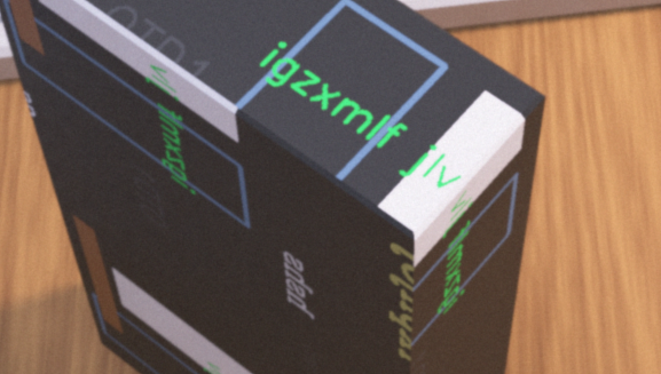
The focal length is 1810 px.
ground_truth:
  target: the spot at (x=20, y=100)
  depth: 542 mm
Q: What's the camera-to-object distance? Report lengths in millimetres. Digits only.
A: 542
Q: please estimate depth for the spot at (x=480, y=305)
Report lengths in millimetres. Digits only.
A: 368
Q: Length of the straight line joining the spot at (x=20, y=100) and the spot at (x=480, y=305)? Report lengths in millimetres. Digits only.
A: 219
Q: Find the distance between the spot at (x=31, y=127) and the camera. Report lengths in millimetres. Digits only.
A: 537
